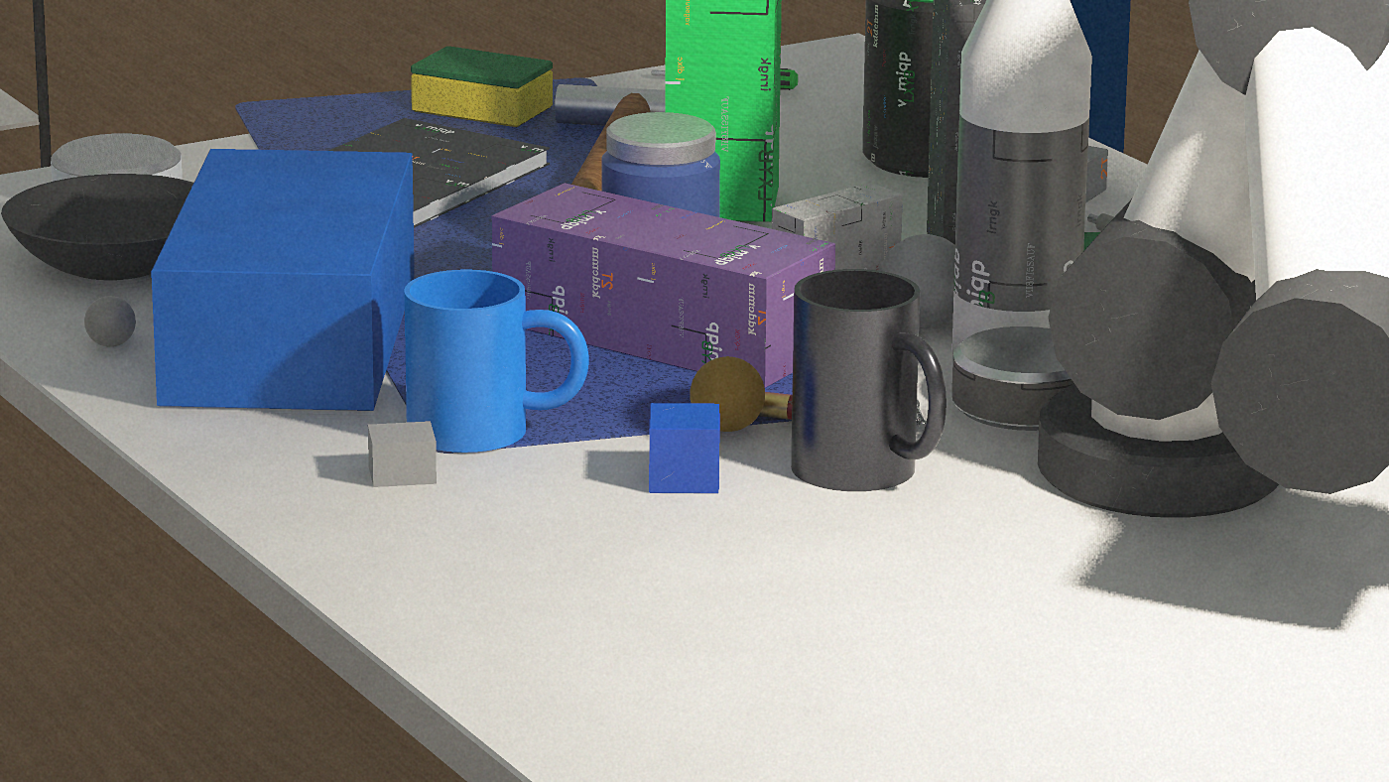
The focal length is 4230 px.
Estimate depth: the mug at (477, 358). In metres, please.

2.35 m

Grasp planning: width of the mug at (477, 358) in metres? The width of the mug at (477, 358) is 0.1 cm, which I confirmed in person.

It looks closer to 0.1 m, so I'd double-check that 0.1 cm.

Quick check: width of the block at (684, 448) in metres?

0.04 m

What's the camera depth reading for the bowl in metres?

2.71 m

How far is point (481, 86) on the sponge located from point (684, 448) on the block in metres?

0.68 m

